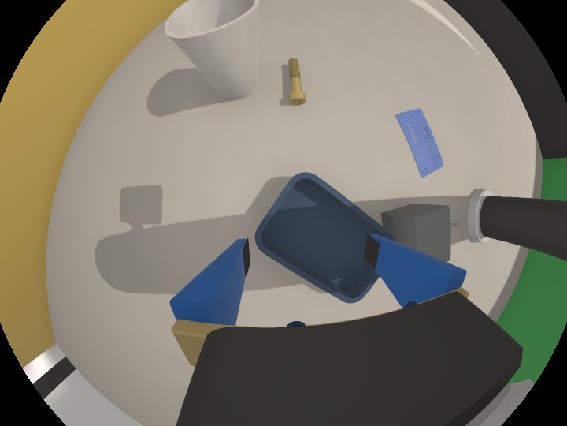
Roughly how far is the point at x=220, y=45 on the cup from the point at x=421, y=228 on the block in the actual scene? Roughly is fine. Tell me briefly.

About 8 in.

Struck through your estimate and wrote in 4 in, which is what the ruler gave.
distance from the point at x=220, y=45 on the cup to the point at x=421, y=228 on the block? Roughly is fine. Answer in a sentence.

It's 4 in, as stated.

